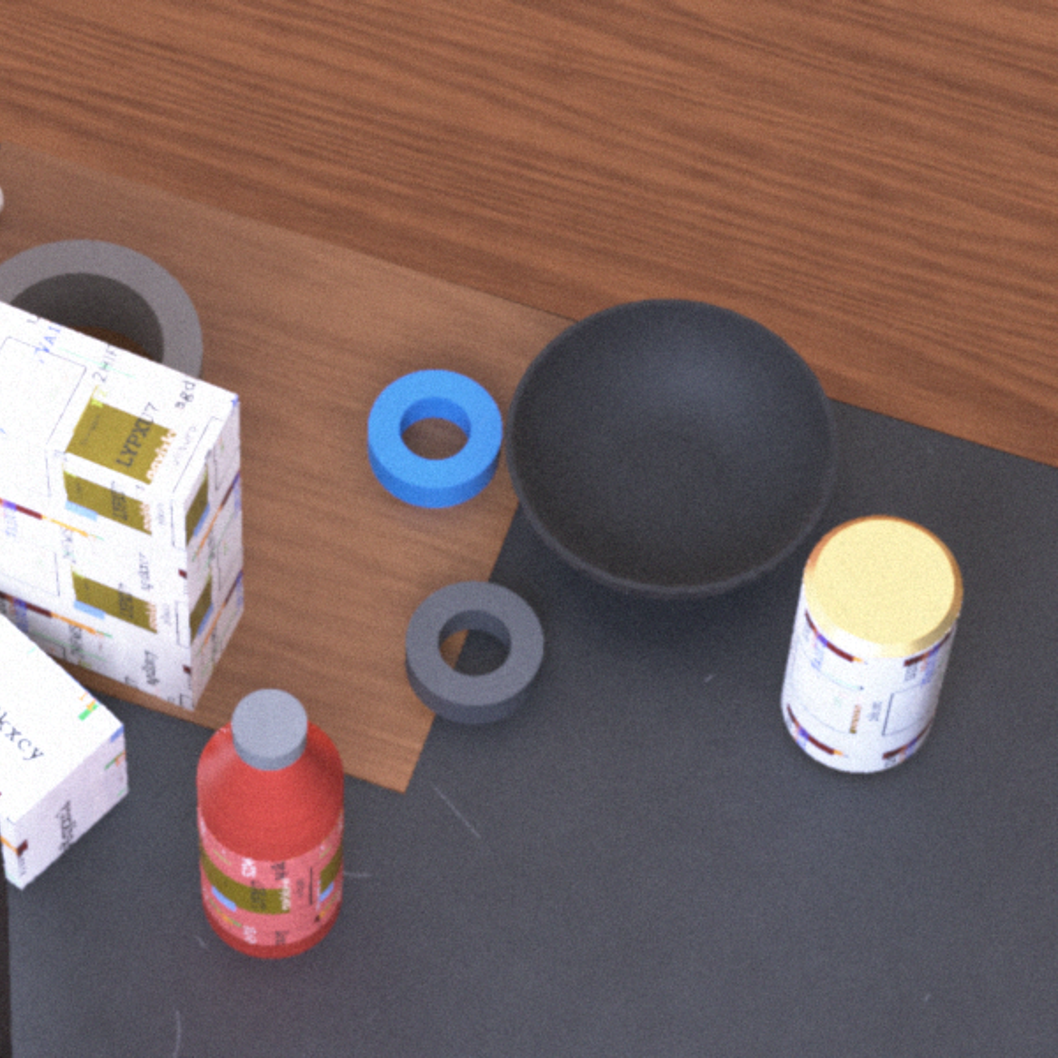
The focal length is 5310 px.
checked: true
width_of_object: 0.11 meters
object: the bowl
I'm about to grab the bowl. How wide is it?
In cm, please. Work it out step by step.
Physical size ≈ 11.0 cm (your figure)
There's nothing to calculate: the width is 11.0 cm.
